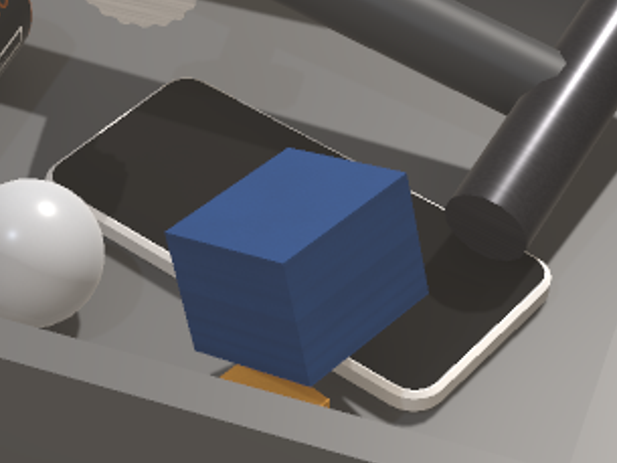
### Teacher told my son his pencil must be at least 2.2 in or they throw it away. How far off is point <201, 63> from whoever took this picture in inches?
The depth at point <201, 63> is 26.6 in.

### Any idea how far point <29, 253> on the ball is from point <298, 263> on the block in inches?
Going straight from point <29, 253> on the ball to point <298, 263> on the block covers 3.4 in.

